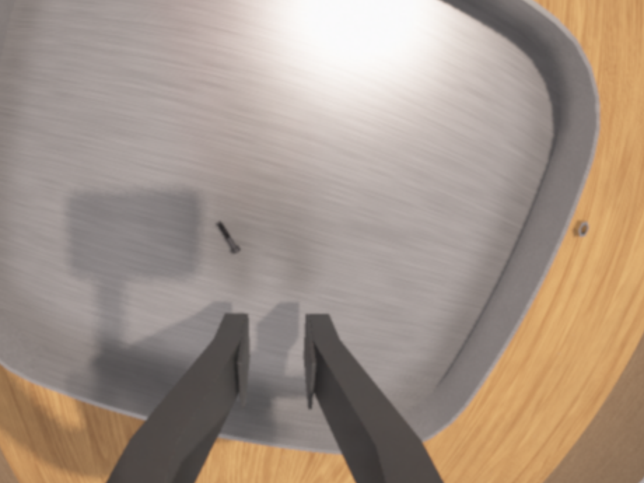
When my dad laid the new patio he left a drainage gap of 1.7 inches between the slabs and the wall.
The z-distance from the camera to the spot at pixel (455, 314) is 8.1 inches.
